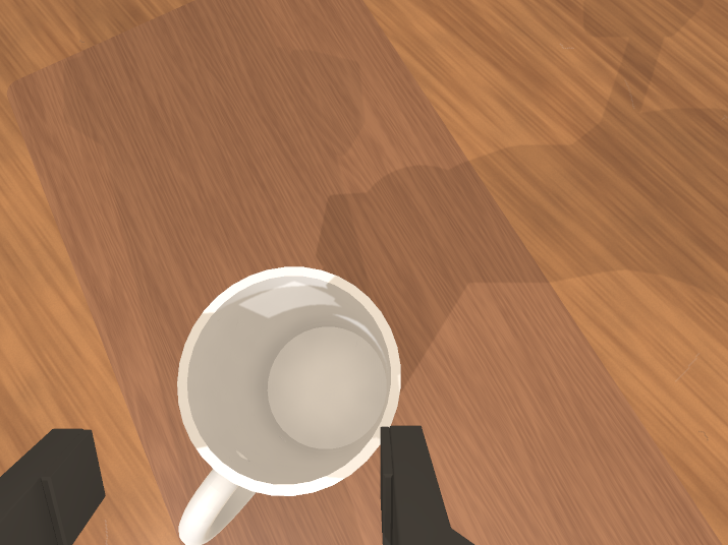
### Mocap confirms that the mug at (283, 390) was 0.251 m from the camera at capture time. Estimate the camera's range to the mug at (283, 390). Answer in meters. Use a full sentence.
The z-distance from the camera to the mug at (283, 390) is 0.251 m.

